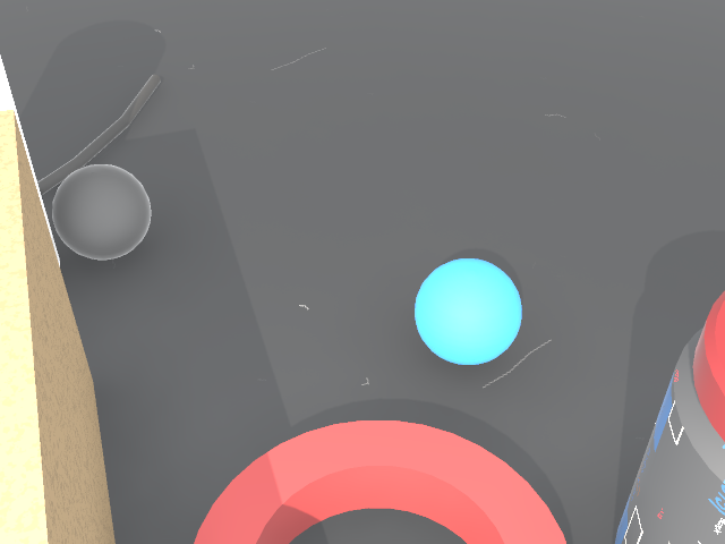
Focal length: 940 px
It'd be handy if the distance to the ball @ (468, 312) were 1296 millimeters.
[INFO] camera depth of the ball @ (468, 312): 331 millimeters.
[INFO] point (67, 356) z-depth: 274 millimeters.
